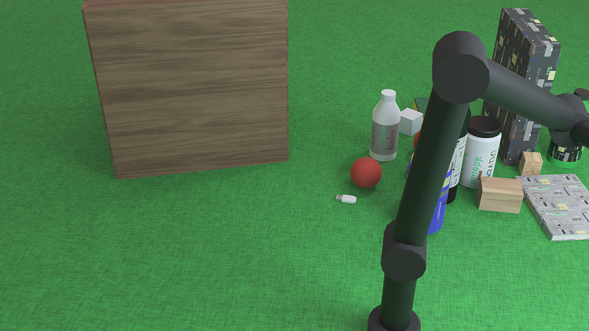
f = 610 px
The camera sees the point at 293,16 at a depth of 2017 mm.
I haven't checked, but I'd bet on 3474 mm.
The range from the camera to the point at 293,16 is 2017 mm.
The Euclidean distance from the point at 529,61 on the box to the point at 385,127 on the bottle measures 302 mm.
